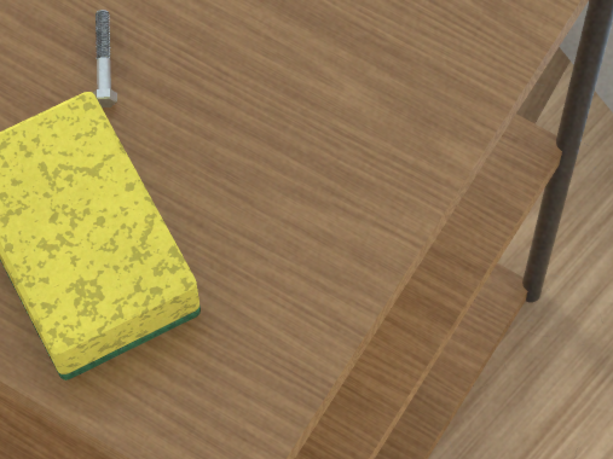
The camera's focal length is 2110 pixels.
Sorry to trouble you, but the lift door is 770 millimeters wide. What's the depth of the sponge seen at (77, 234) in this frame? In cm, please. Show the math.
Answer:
True size ≈ 6.2 cm
Edge pixels: (6, 270), (149, 197)
Apparent size = √((149 − 6)² + (270 − 197)²) = 161 px
Depth = focal length × true size ÷ apparent size = 2110 × 6.2 ÷ 161 = 81.3 cm
